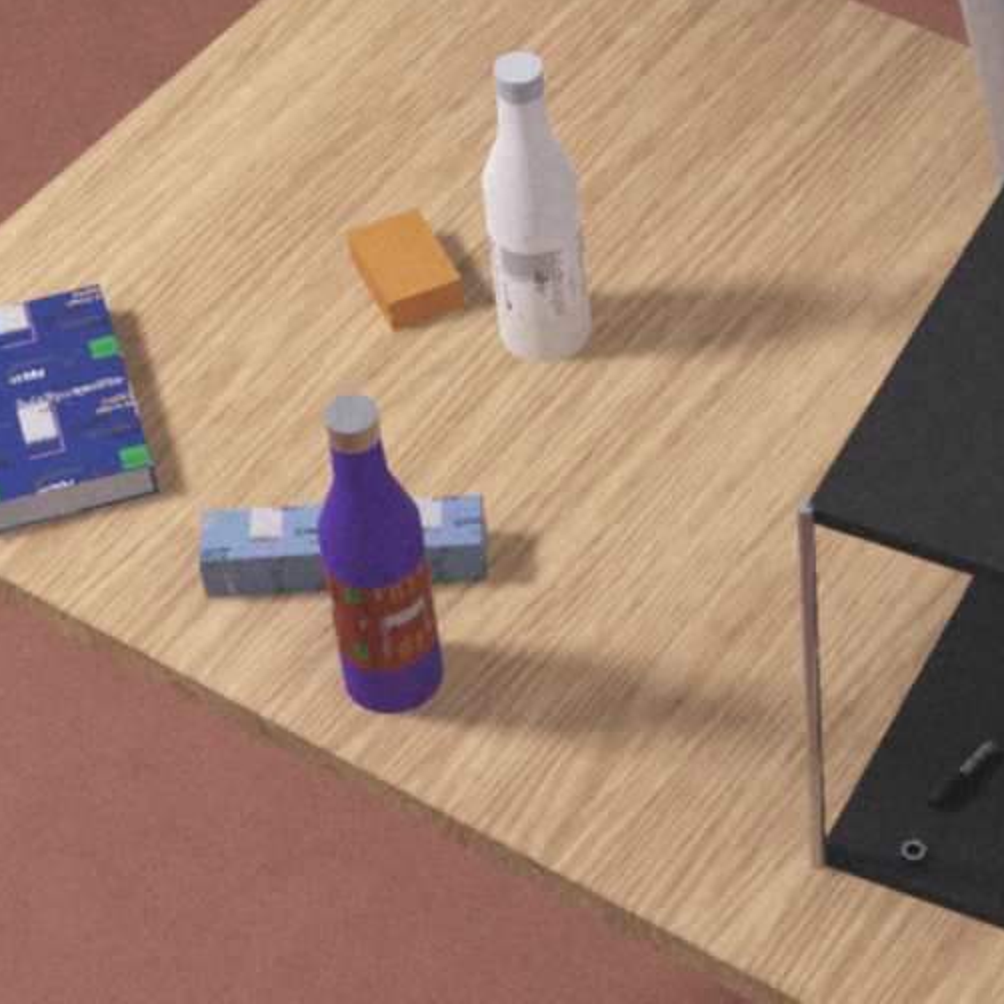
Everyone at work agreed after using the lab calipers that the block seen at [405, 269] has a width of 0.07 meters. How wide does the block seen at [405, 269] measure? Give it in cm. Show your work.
True size = 7.0 cm (your figure)
No estimate is needed, so the answer is 7.0 cm.
